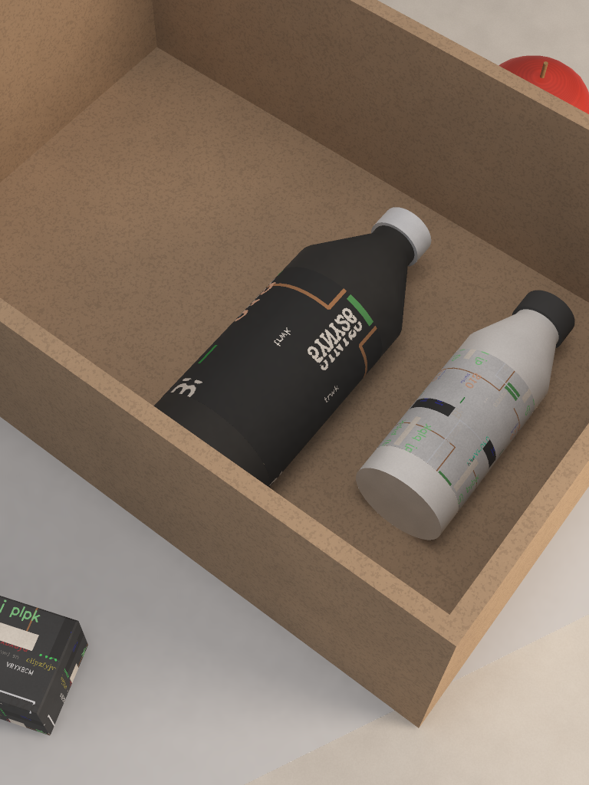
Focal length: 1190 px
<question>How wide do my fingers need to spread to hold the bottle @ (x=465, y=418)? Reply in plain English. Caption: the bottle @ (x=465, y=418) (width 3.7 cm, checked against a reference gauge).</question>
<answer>In reality, the bottle @ (x=465, y=418) is 3.7 cm wide.</answer>
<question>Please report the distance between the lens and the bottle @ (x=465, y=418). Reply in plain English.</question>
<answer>In camera coordinates, the bottle @ (x=465, y=418) has a depth of 42.9 cm.</answer>
